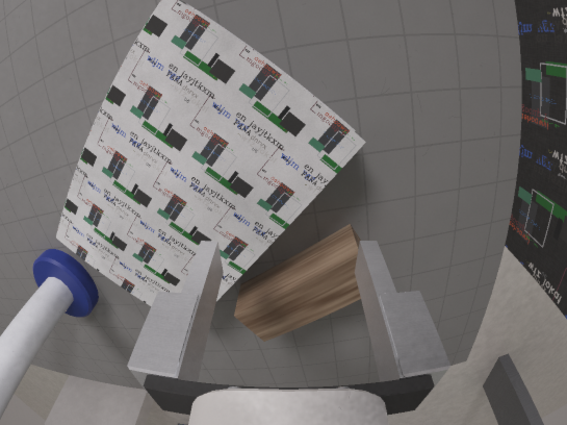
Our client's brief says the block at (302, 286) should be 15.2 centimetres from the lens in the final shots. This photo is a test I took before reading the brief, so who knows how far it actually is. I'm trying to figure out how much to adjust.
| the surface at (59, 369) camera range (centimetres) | 41.2 |
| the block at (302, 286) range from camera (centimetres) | 21.7 |
